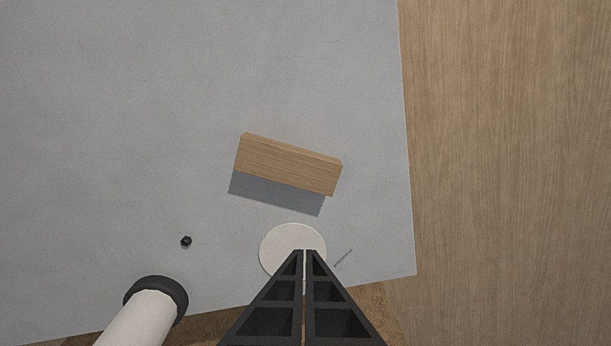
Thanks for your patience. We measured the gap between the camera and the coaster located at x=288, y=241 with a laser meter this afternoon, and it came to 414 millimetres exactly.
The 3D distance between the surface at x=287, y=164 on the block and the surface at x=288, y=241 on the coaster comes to 138 millimetres.
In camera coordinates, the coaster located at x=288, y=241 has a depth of 414 millimetres.
